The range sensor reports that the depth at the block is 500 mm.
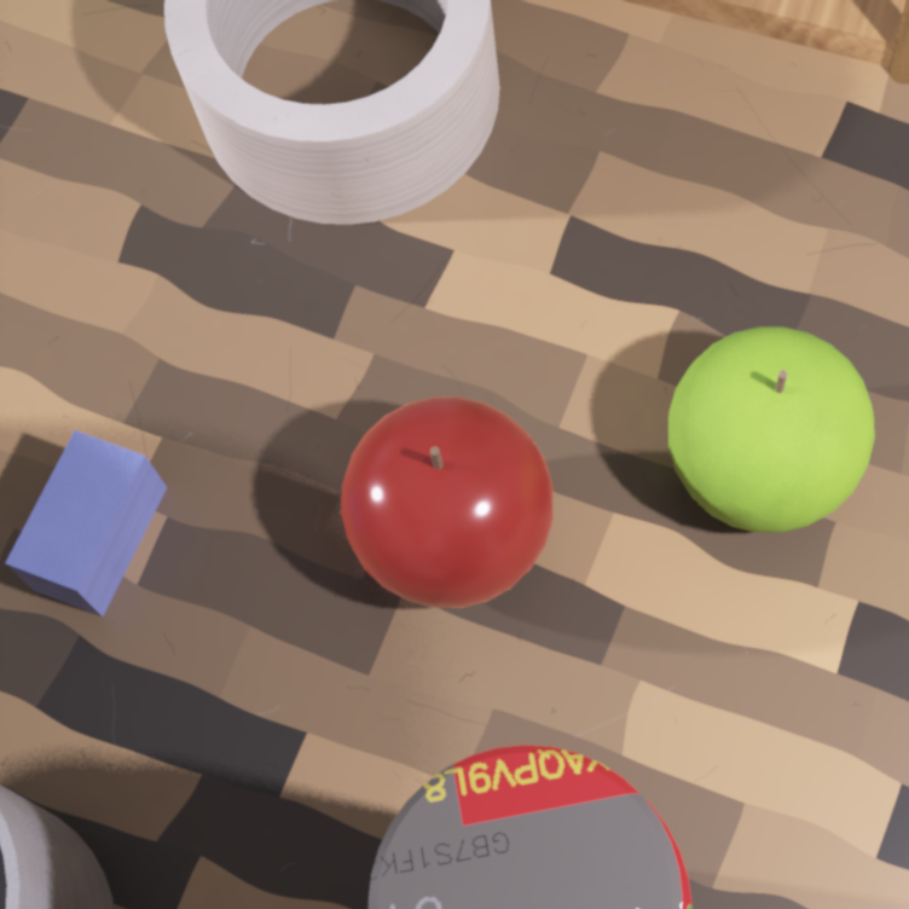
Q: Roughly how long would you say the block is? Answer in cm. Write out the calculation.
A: Depth ≈ 50.0 cm (from the question)
Endpoints: (51, 596), (124, 449)
Apparent size = √((124 - 51)² + (596 - 449)²) = 164 px
Focal length ≈ 1650 px
Real size = depth × apparent size / focal length = 50.0 × 164 / 1650 = 5.0 cm
